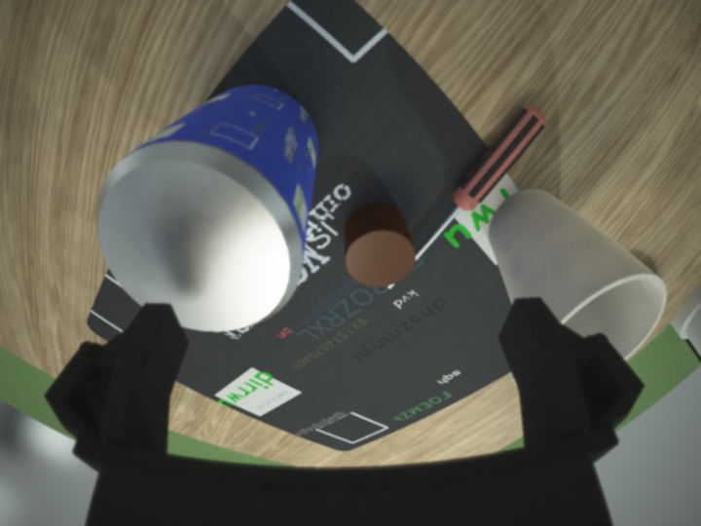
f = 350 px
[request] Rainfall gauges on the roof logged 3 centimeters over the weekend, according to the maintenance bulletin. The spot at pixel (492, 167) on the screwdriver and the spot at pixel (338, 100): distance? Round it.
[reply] around 9 centimeters
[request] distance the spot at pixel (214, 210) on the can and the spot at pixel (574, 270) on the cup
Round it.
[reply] around 15 centimeters
